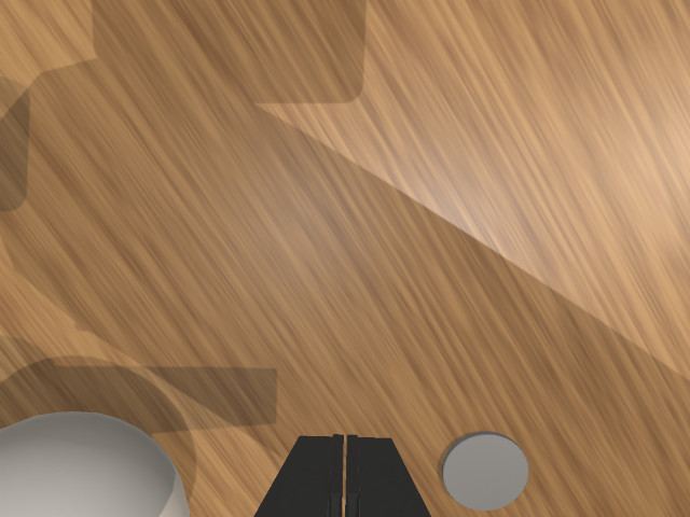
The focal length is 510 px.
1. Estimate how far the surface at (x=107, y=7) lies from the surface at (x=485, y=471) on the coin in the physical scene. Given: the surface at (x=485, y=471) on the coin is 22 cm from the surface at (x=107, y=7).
It's 22 cm.
